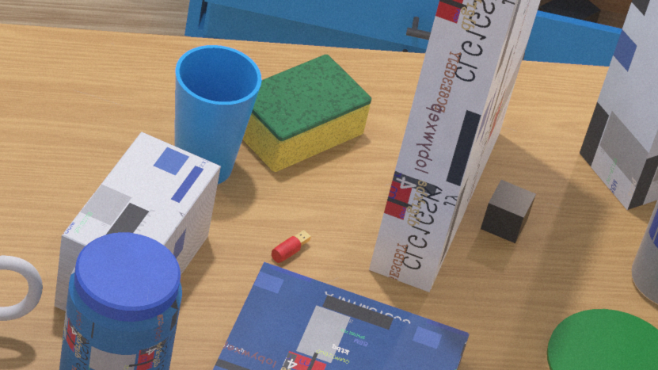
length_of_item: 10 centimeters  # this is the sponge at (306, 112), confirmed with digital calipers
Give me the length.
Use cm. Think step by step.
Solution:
True span = 10.0 cm (from the question)
Answer: 10.0 cm
